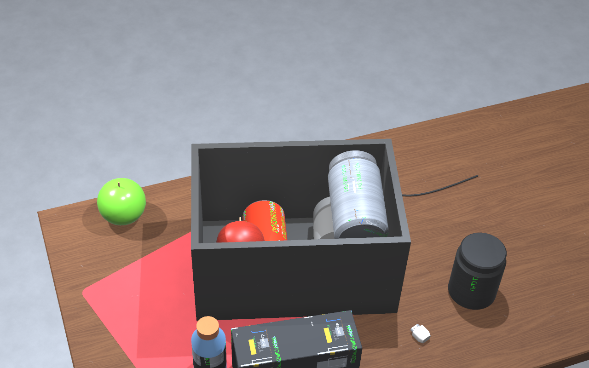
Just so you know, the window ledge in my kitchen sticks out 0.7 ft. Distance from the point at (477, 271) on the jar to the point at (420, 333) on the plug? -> 0.4 ft.
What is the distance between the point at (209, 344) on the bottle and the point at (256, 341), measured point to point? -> 0.2 ft.
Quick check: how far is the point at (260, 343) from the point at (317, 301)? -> 0.5 ft.
